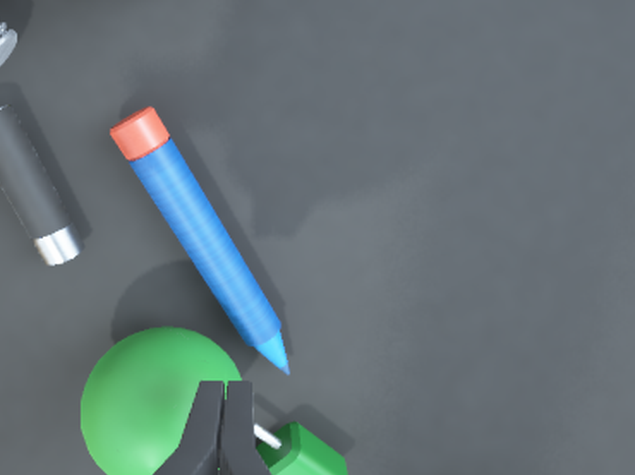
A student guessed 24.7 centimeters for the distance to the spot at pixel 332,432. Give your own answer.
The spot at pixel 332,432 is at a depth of 23.5 centimeters.
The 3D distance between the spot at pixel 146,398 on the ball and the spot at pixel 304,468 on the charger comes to 8.3 centimeters.
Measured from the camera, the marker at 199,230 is 17.5 centimeters away.
